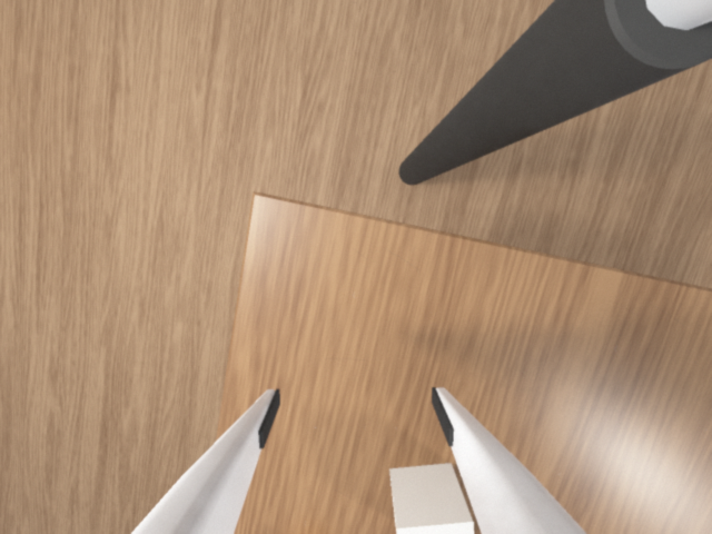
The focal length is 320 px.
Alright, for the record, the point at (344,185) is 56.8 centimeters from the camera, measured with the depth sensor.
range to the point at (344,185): 56.8 centimeters
